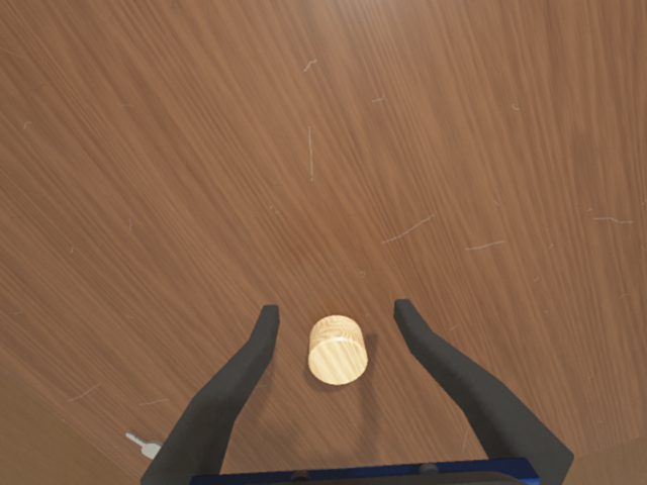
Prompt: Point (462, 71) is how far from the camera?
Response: about 15.8 centimeters

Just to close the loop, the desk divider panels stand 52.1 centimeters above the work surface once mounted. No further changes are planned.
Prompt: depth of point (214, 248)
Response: about 19.3 centimeters

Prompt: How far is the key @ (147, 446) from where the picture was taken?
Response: about 25.6 centimeters

